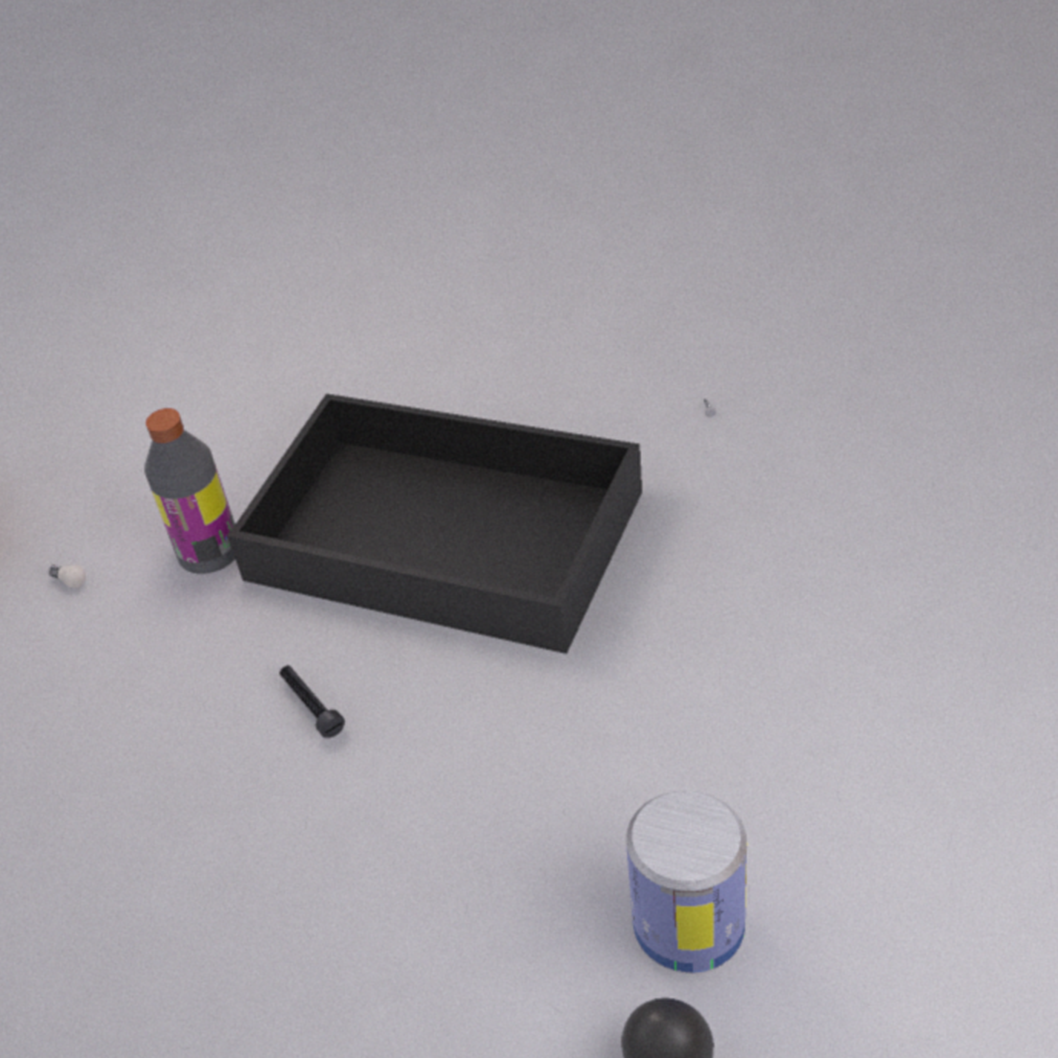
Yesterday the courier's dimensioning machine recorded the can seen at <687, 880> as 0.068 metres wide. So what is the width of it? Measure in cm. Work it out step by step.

Actual span ≈ 6.8 cm (from the question)
So the width is 6.8 cm.
